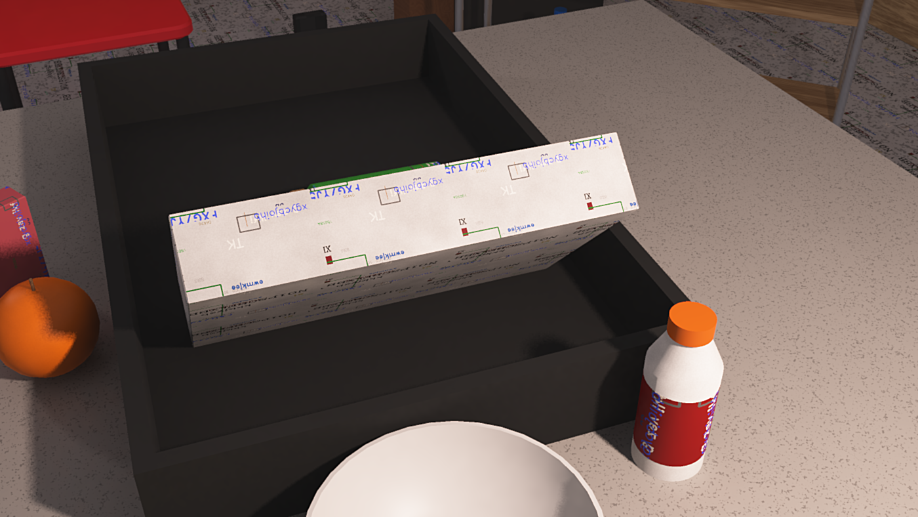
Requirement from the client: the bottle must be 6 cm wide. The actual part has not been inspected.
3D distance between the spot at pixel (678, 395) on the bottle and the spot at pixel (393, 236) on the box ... 21 cm
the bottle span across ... 4.9 cm
